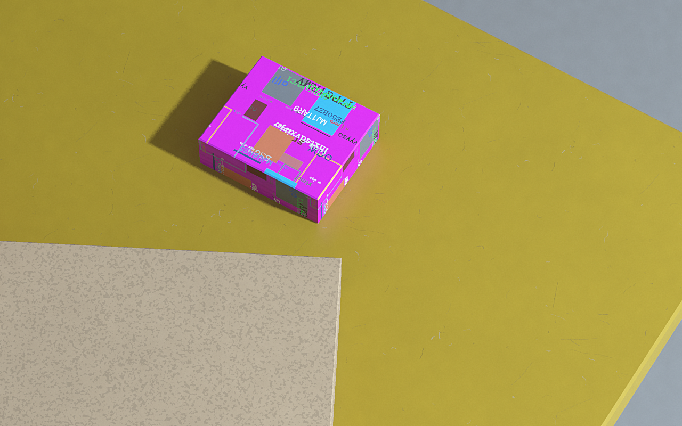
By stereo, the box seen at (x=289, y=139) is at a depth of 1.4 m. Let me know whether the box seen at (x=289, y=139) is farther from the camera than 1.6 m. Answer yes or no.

No.

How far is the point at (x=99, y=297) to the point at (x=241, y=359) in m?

0.1

